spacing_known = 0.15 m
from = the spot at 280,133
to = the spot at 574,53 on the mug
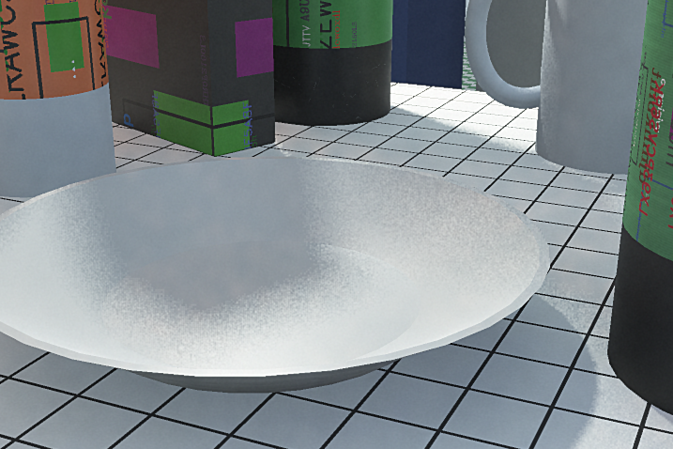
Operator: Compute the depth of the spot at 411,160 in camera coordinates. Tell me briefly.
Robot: 0.445 m.
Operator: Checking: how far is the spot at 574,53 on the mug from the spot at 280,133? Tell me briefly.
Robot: 0.15 m
